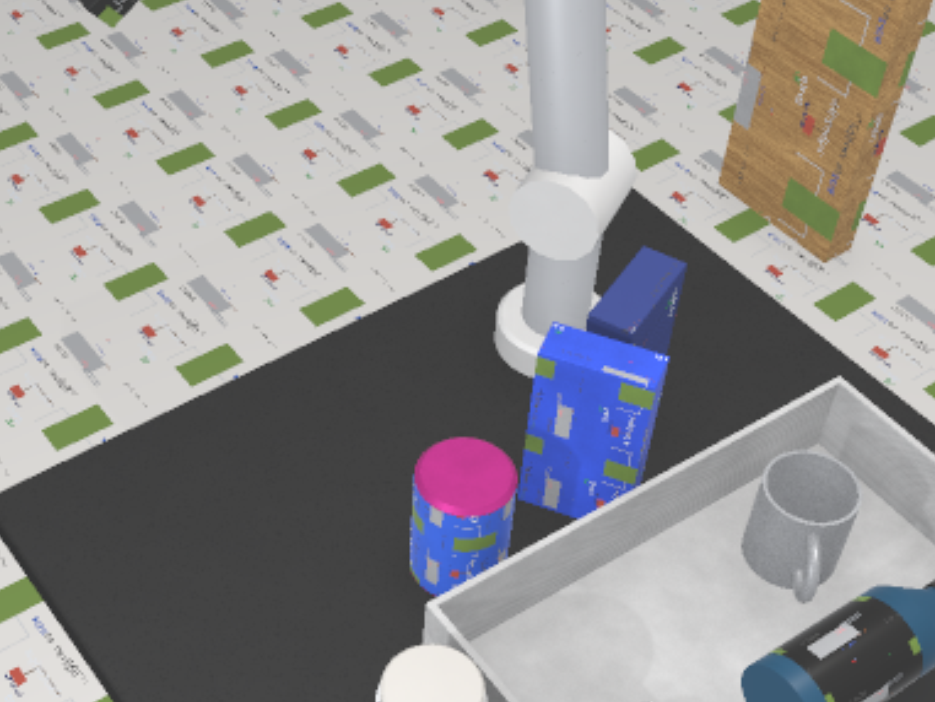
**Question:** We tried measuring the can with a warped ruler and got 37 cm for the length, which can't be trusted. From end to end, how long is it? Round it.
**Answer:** 11 cm

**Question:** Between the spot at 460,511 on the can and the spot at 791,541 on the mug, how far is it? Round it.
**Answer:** 25 cm

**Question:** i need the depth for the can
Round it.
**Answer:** 107 cm

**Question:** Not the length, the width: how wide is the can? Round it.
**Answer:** 7 cm

